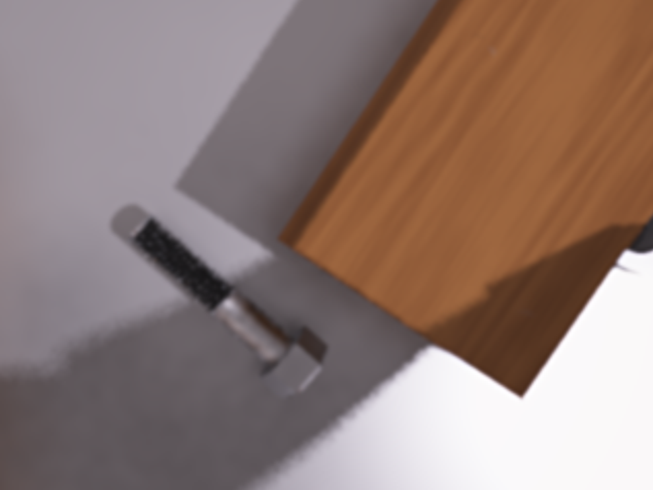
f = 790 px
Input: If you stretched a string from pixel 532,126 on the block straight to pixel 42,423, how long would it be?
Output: Approx. 3.3 in
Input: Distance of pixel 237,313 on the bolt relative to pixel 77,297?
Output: Approx. 1 in
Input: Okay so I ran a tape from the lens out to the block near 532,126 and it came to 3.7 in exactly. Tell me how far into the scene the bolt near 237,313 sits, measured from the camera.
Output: Approx. 4.4 in
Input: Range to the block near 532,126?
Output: 3.7 in
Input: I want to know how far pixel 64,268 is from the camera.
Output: Approx. 4.5 in
